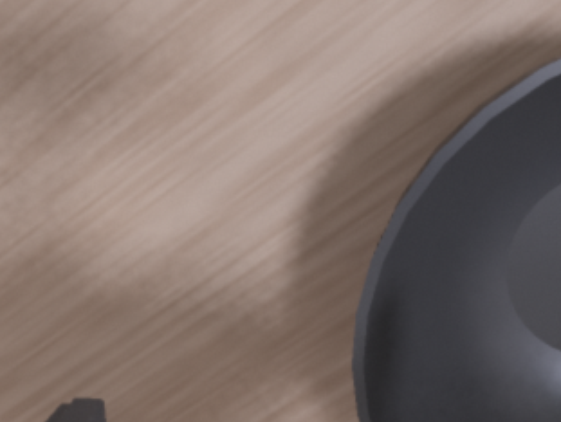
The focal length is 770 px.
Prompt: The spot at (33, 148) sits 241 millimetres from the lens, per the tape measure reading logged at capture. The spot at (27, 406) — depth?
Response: ~271 millimetres

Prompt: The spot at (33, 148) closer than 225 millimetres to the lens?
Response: no

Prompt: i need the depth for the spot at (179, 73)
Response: ~230 millimetres

